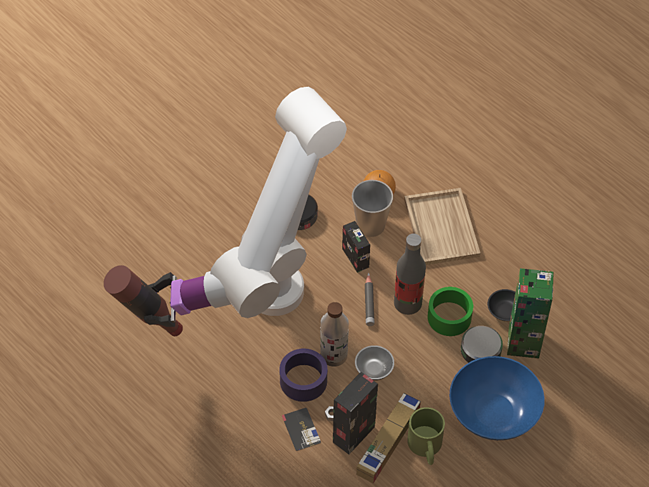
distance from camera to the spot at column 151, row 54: 3.75 m
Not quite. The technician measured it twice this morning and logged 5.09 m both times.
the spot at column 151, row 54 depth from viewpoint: 5.09 m
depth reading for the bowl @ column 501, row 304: 4.54 m
